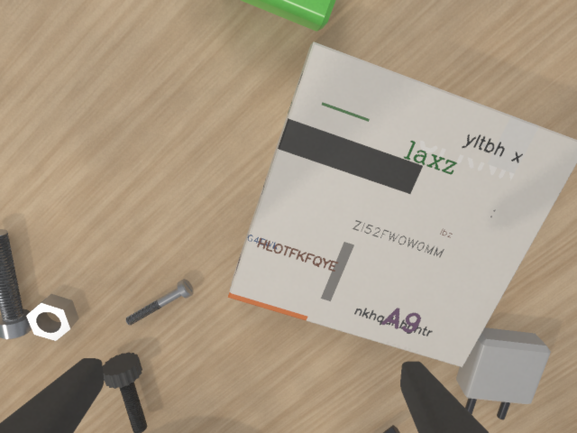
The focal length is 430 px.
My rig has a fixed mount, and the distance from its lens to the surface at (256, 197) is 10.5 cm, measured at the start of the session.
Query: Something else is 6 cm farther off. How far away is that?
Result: 16.5 cm
